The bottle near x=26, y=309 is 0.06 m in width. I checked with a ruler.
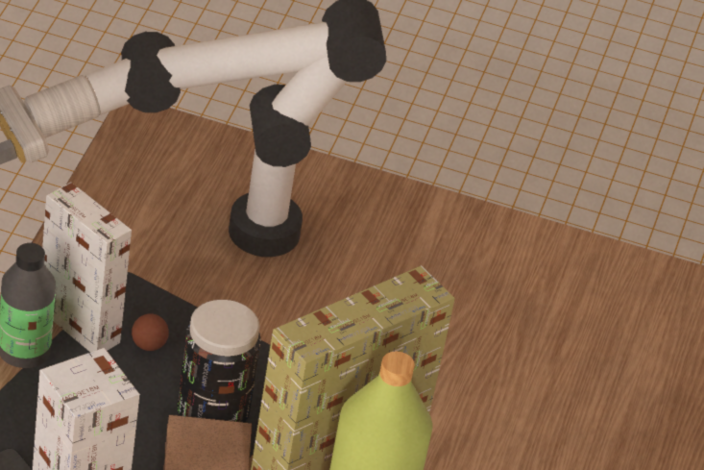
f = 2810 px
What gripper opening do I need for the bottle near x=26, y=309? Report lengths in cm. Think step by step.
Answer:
Real size = 6.0 cm (given)
No estimate is needed, so the answer is 6.0 cm.
